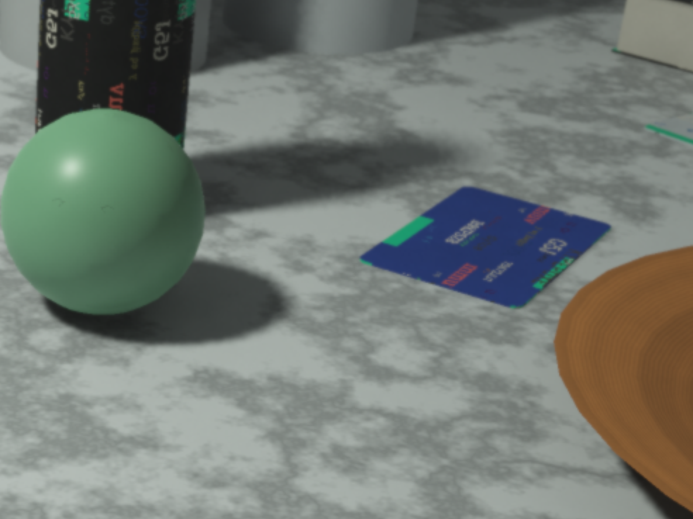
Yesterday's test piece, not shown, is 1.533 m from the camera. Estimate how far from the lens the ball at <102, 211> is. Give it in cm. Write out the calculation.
Physical span ≈ 5.5 cm
Opposite edges: (30, 139), (175, 283)
Span in pixels = √((175 - 30)² + (283 - 139)²) = 204 px
Focal length ≈ 1620 px
Depth = focal length · physical span / span in pixels = 1620 · 5.5 / 204 = 43.7 cm
